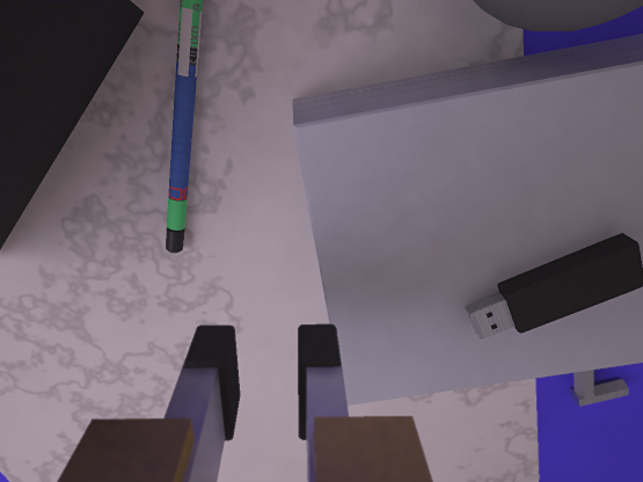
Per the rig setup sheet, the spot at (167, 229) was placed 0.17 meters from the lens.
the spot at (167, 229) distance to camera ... 0.17 meters.
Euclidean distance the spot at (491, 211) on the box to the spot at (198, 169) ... 0.107 meters.
